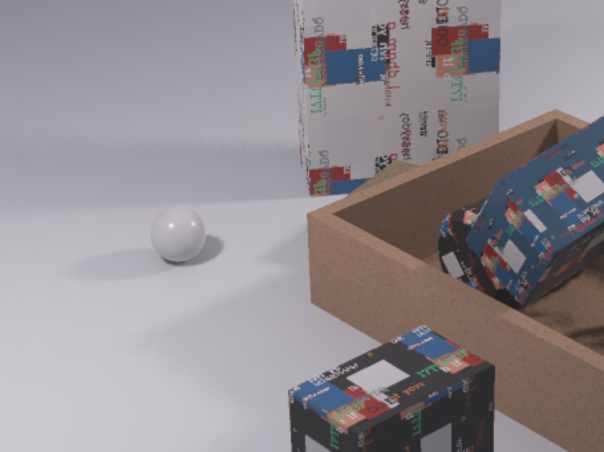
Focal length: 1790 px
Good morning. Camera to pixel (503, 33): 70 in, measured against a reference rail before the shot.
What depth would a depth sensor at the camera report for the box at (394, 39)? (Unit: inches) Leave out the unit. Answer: 56.1
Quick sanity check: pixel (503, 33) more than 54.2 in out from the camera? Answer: yes
